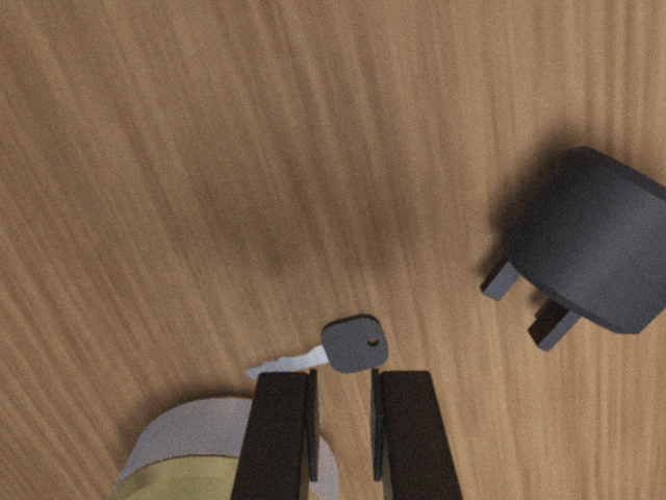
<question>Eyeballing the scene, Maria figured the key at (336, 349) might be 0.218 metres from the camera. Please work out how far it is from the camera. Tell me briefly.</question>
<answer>The key at (336, 349) is at a depth of 0.161 metres.</answer>
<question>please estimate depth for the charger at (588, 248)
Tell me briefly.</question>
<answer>Seen from the camera, the charger at (588, 248) lies at a depth of 0.107 metres.</answer>
